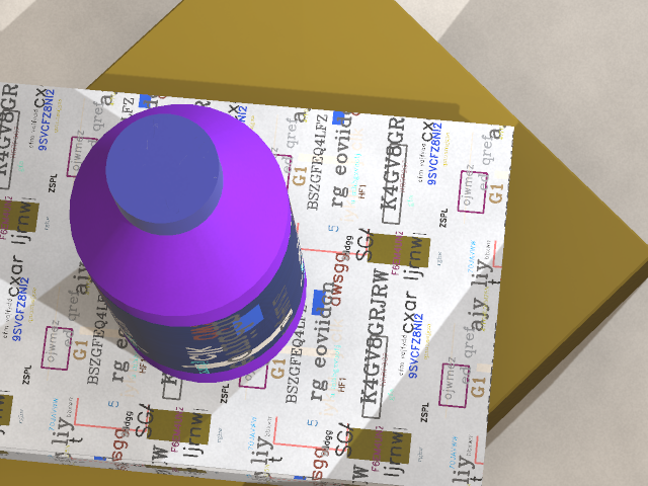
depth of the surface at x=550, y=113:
35 inches
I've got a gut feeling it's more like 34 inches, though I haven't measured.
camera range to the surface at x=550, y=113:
35 inches
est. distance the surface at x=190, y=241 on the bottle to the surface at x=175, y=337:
2.1 inches
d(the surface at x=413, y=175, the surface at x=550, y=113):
3.1 inches
